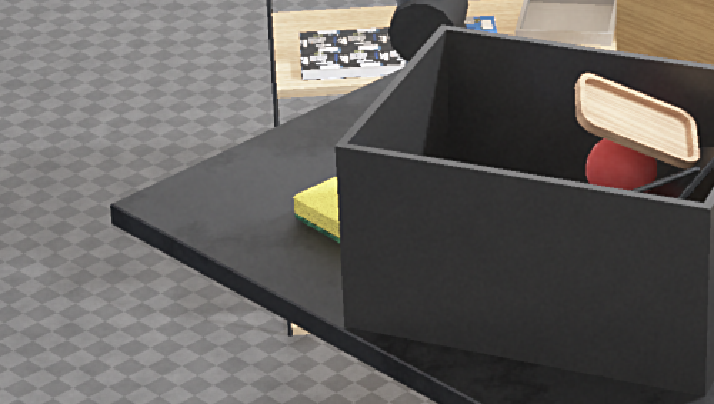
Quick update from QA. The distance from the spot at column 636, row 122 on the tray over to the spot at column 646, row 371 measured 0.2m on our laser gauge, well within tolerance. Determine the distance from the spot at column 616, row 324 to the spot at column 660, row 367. roughly 0.05m
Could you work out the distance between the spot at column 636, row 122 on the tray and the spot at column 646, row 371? 0.2m
